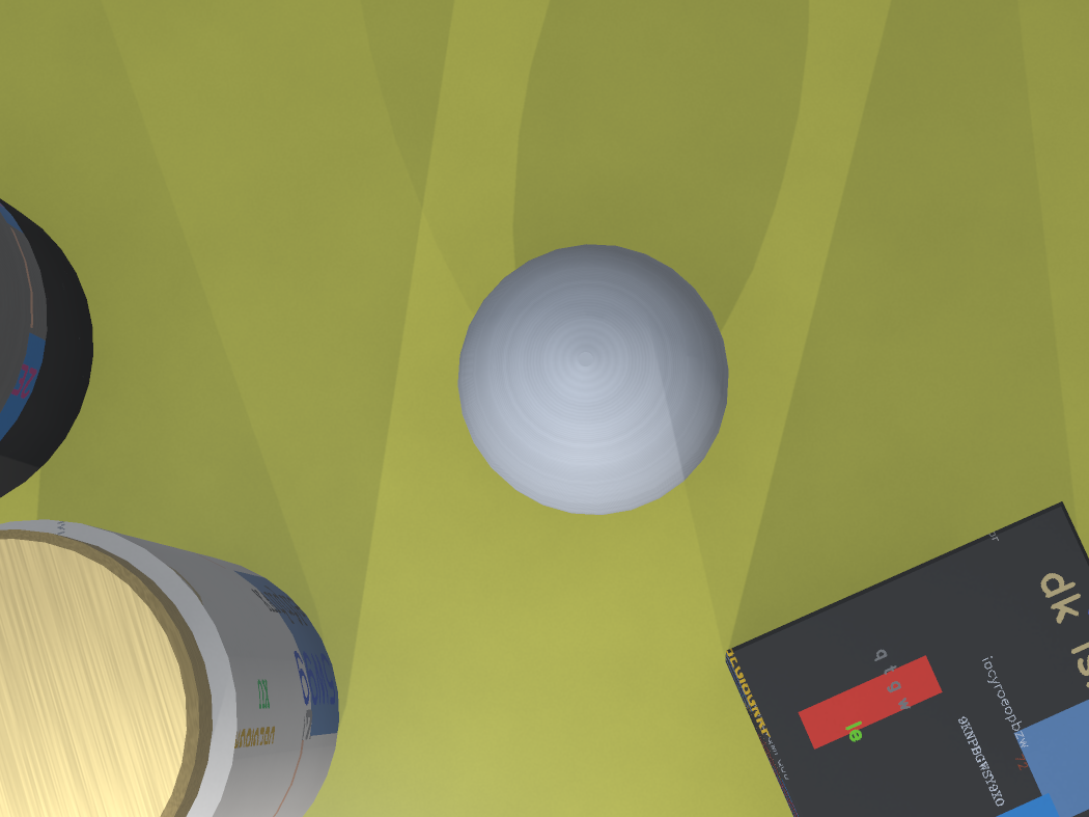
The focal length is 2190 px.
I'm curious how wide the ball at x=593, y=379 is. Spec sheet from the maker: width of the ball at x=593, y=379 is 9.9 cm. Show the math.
Actual size = 9.9 cm (from the question)
No estimate is needed, so the answer is 9.9 cm.
